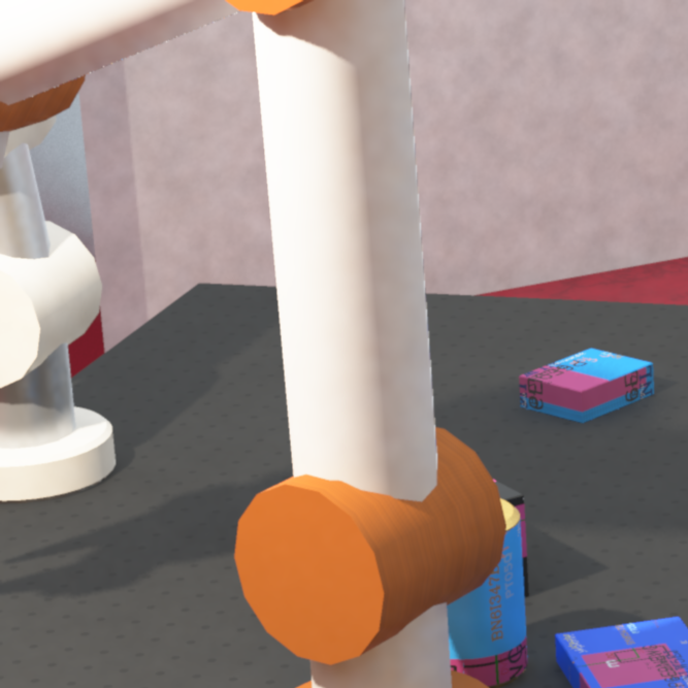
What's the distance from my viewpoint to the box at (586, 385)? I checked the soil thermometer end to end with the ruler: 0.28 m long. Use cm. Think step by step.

Physical size ≈ 10.5 cm
Endpoints: (527, 408), (647, 362)
Size in pixels = sqrt((647 - 527)^2 + (408 - 362)^2) = 129 px
Focal length ≈ 3020 px
Depth = focal length * physical size / size in pixels = 3020 * 10.5 / 129 = 245.8 cm
